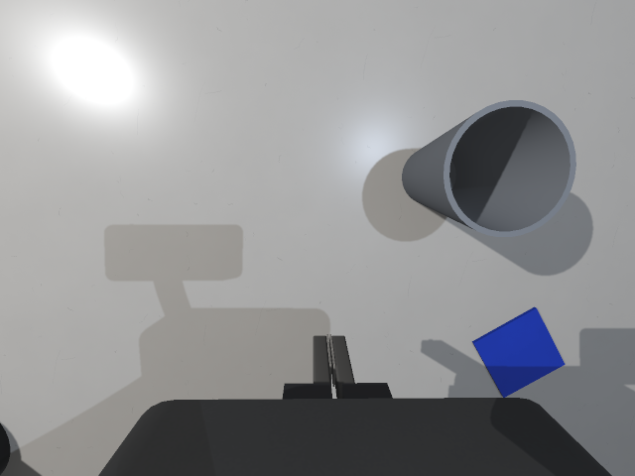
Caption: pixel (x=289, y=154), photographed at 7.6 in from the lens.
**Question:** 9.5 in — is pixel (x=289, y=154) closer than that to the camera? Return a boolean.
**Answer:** true

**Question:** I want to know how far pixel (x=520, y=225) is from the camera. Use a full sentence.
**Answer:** Measured from the camera, pixel (x=520, y=225) is 4.9 in away.

